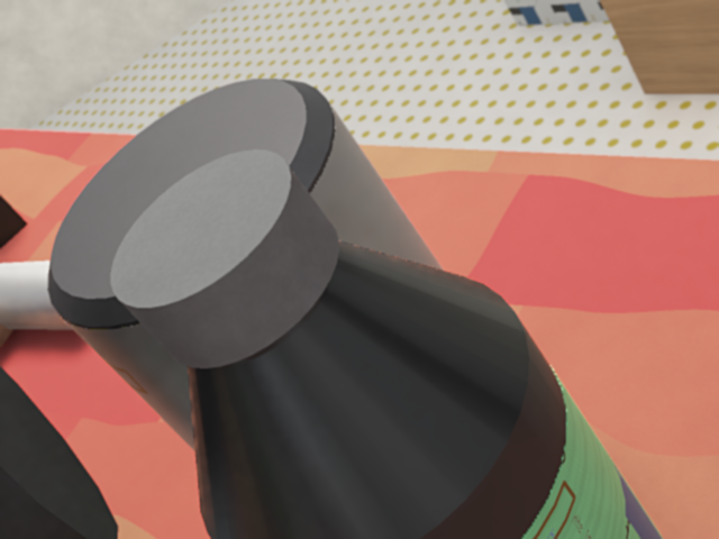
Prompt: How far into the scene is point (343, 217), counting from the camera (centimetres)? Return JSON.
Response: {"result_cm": 24.1}

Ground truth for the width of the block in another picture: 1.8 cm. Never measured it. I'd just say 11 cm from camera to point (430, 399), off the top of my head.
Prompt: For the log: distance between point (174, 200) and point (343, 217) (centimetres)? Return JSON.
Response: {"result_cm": 7.2}

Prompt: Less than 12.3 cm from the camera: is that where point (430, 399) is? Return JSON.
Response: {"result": false}

